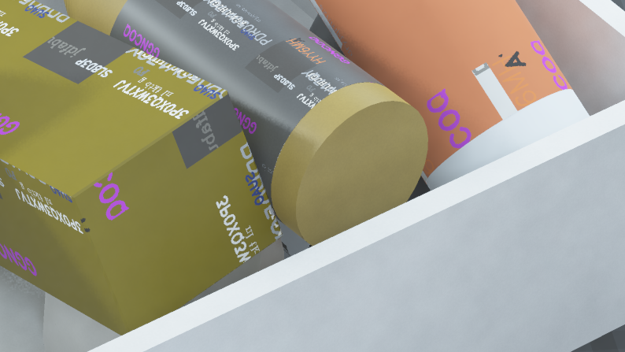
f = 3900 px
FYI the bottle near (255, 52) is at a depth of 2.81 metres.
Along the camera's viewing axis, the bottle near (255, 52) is 2.81 metres out.
